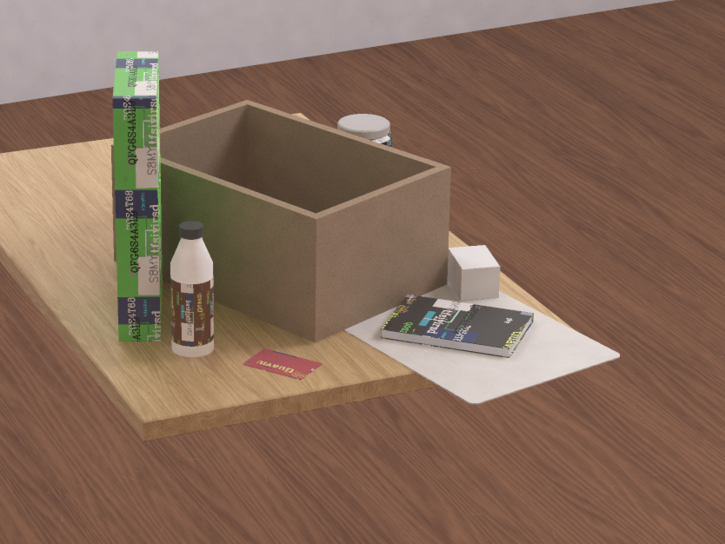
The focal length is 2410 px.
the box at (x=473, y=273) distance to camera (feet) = 10.5
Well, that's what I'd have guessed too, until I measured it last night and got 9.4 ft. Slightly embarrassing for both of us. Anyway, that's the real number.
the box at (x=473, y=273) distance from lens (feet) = 9.4
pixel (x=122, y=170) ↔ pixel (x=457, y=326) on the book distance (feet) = 1.4
